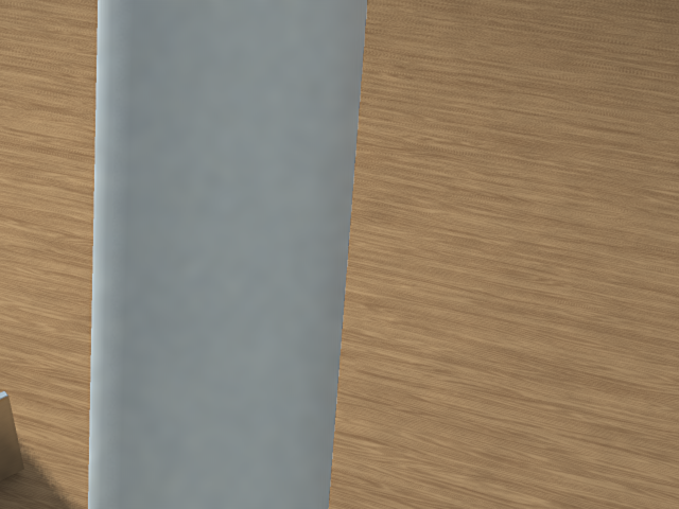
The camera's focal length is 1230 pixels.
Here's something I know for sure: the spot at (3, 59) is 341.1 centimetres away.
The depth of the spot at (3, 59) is 341.1 centimetres.
